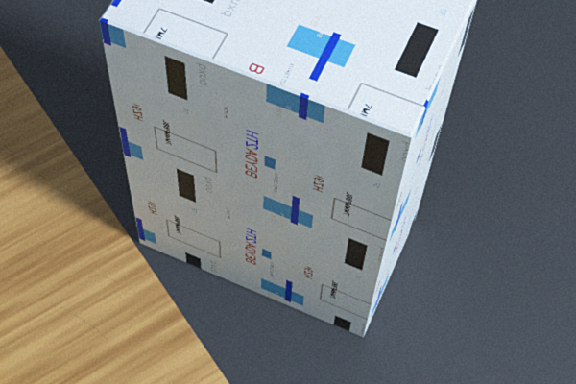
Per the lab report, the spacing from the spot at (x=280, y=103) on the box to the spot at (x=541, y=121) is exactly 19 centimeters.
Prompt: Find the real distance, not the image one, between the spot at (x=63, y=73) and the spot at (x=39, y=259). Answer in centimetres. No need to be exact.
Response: 9

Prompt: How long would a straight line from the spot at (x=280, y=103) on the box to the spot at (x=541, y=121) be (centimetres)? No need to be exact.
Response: 19

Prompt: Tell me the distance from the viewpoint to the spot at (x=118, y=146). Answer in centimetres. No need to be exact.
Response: 44

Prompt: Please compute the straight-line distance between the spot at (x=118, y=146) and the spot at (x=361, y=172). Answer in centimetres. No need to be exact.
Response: 16

